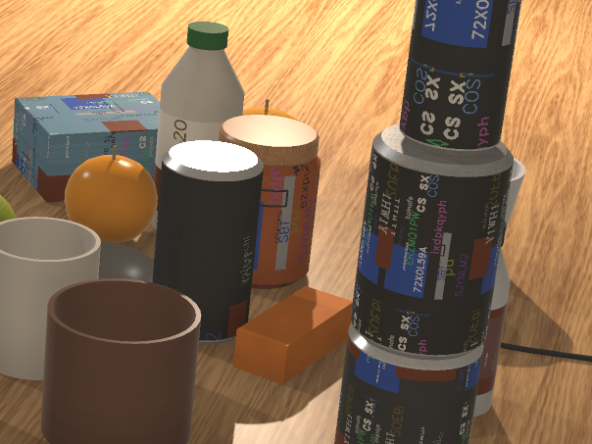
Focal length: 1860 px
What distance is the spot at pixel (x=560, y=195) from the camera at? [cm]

156.1

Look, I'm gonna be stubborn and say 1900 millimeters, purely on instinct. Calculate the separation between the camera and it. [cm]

156.1

